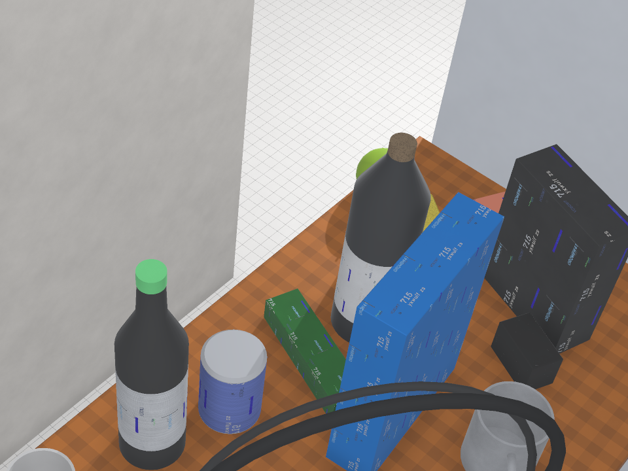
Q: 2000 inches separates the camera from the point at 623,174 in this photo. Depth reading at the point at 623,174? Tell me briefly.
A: About 61.9 inches, going by the photo. Is 2000 inches a typo?
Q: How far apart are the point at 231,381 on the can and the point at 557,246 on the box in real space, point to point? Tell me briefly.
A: Approximately 16.7 inches.
